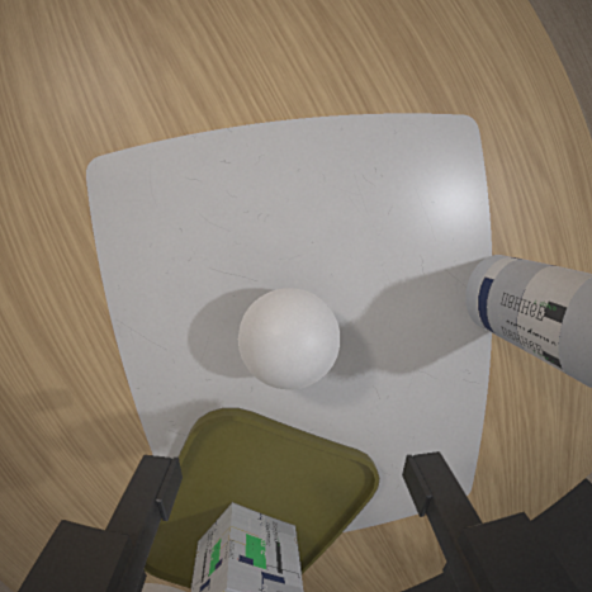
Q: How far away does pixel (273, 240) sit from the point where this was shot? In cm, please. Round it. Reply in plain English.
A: Pixel (273, 240) sits about 21 centimeters away.
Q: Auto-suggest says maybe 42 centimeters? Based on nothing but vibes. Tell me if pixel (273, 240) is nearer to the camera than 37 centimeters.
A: yes
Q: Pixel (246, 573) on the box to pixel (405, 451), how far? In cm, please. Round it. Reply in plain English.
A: Roughly 15 centimeters in a straight line.
